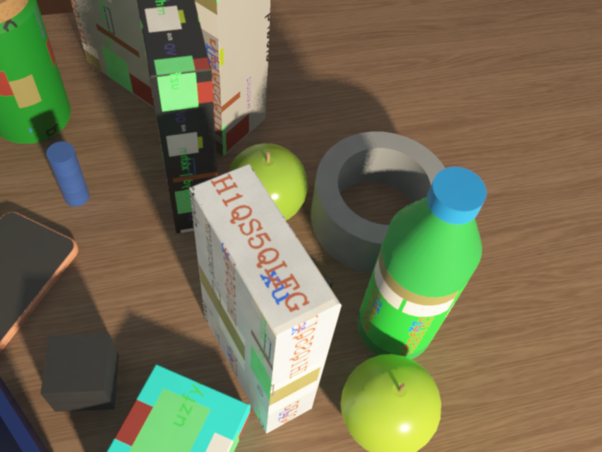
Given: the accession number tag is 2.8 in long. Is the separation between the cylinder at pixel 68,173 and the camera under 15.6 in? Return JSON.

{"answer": false}

